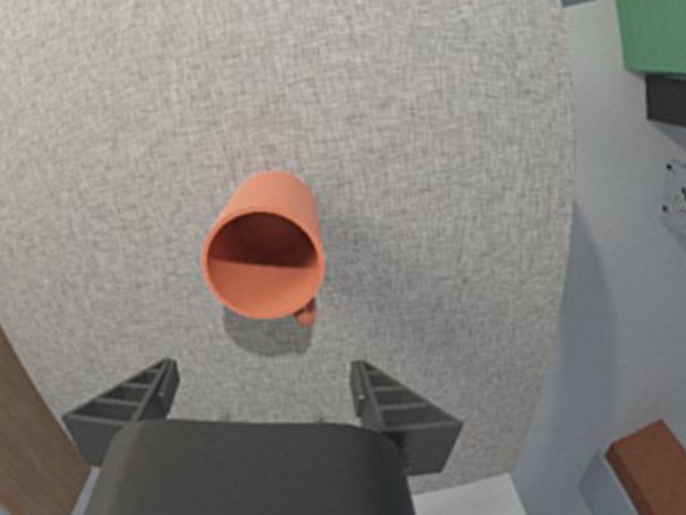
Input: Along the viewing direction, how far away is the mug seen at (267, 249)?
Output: 33.6 cm.
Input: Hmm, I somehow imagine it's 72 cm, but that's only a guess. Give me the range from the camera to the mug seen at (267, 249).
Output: 33.6 cm.
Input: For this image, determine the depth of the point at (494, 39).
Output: 28.3 cm.
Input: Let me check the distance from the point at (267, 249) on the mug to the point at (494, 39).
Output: 27.8 cm.
